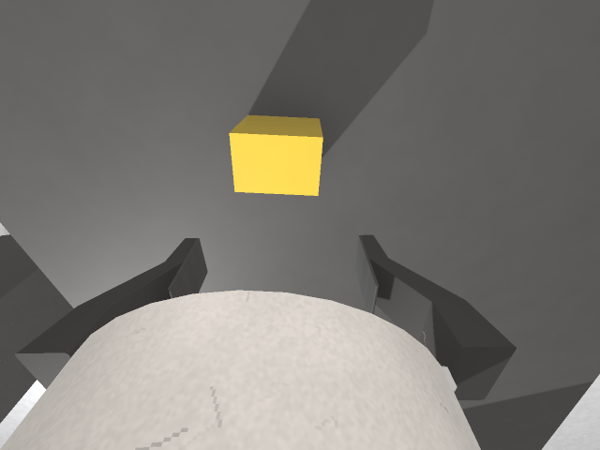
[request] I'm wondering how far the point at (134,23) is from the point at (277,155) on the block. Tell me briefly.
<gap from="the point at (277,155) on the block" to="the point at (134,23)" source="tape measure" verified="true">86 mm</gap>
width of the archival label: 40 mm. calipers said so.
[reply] Straight line: 86 mm.
